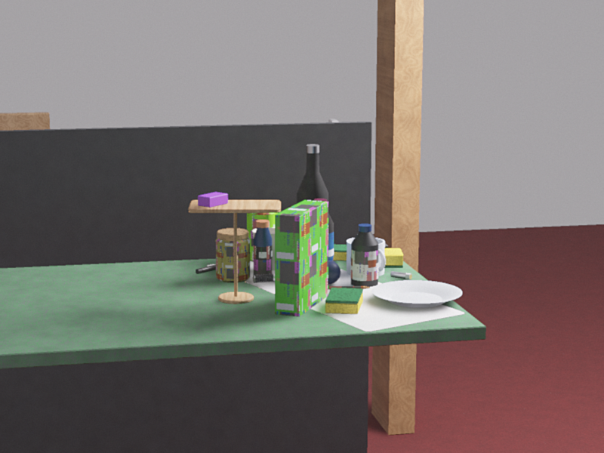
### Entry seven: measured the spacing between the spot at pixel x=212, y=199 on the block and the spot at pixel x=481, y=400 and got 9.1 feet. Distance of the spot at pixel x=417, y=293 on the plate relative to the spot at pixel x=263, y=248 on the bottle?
~1.4 feet

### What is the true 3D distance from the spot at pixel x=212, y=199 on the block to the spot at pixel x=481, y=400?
9.1 feet

